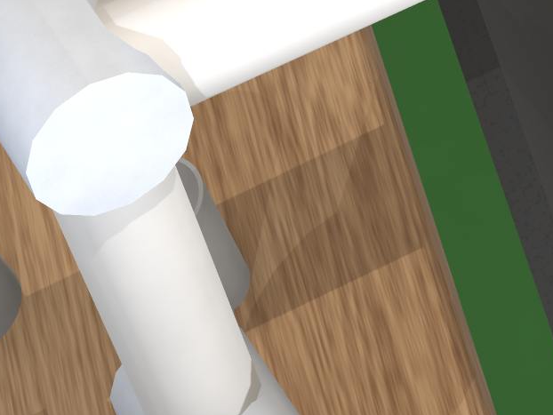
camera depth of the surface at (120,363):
1.9m
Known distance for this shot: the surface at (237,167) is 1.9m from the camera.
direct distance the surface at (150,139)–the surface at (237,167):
0.5m
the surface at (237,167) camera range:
1.9m
